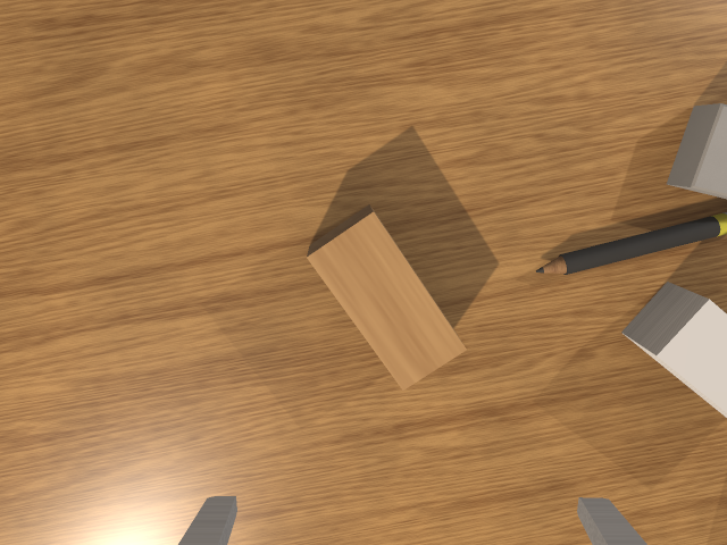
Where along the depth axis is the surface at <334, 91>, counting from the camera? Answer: Close to 326 mm.
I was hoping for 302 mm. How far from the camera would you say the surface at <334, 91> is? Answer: The depth is 326 mm.
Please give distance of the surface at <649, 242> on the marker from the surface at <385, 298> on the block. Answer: 173 mm
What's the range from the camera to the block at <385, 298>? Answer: The camera is 319 mm from the block at <385, 298>.
